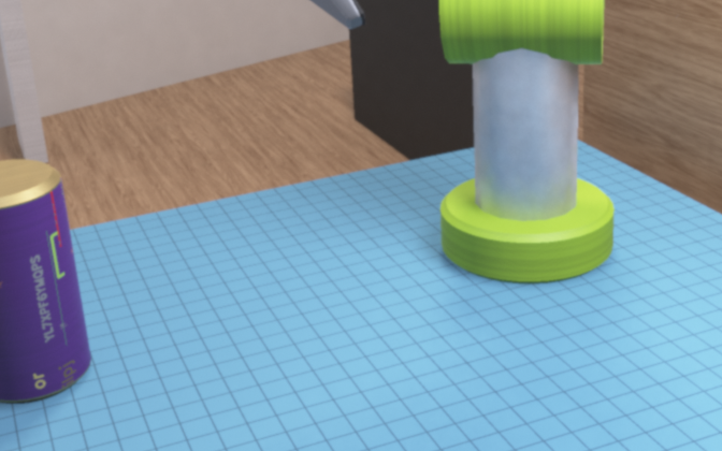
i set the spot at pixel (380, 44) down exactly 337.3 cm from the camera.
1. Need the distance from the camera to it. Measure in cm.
337.3 cm
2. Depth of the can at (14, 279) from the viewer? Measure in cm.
68.1 cm
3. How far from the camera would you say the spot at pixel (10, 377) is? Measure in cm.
70.9 cm
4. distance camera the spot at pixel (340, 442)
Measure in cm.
66.5 cm
